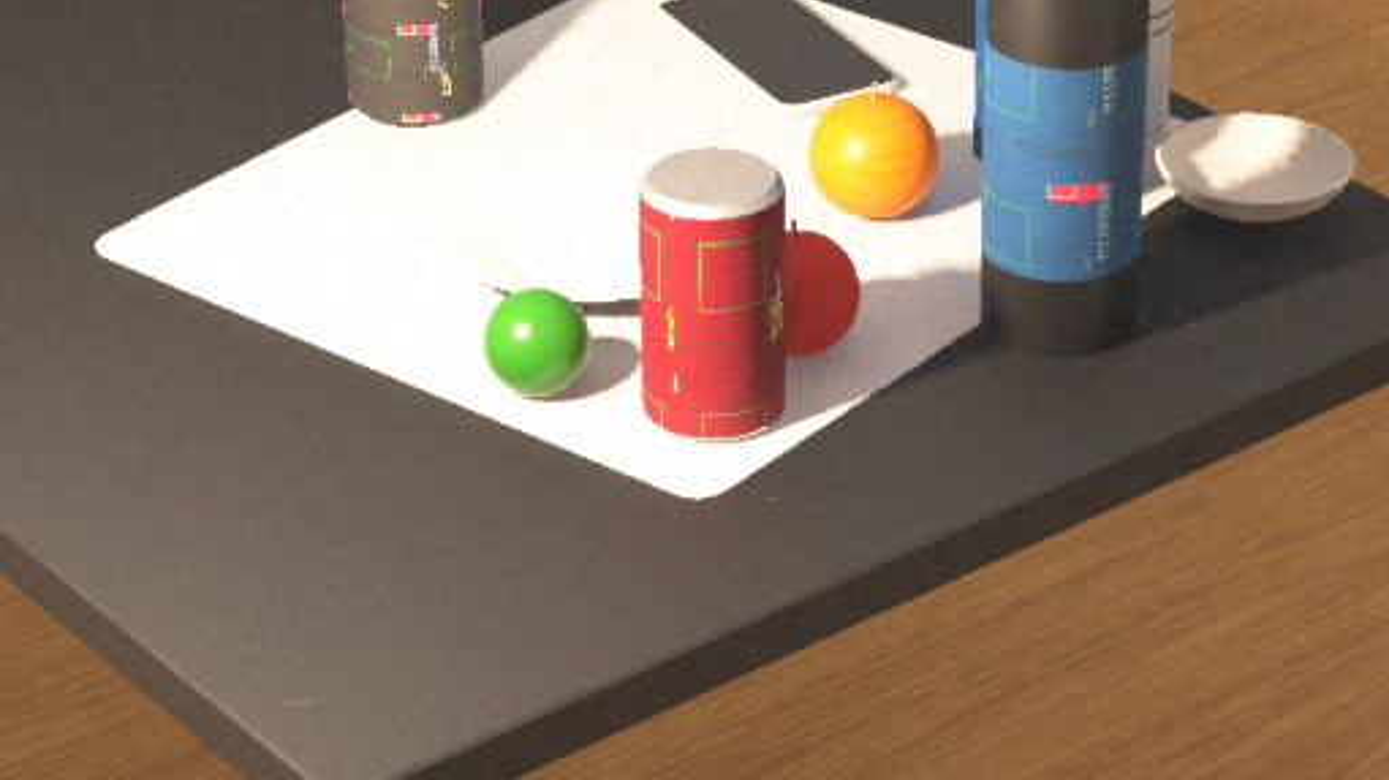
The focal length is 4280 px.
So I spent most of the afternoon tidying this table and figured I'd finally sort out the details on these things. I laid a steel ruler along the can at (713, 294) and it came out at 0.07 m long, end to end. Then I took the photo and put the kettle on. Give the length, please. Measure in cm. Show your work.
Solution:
True size = 7.0 cm (from the question)
So the length is 7.0 cm.
